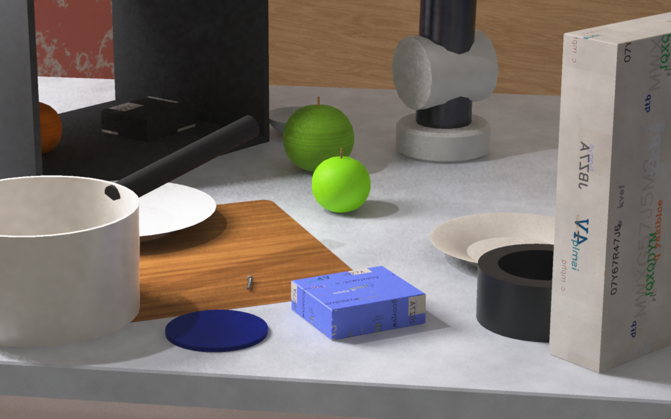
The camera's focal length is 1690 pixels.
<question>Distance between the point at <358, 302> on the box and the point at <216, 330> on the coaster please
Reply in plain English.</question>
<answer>The segment joining the point at <358, 302> on the box and the point at <216, 330> on the coaster has a length of 0.4 feet.</answer>
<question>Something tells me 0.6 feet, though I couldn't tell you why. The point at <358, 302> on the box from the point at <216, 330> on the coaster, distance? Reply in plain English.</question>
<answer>The point at <358, 302> on the box and the point at <216, 330> on the coaster are 0.4 feet apart.</answer>
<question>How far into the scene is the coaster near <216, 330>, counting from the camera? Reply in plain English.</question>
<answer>The z-distance from the camera to the coaster near <216, 330> is 4.6 feet.</answer>
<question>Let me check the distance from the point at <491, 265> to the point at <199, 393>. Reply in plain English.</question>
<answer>From the point at <491, 265> to the point at <199, 393> it is 0.9 feet.</answer>
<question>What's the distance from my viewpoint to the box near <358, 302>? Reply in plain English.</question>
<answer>Along the camera's viewing axis, the box near <358, 302> is 4.6 feet out.</answer>
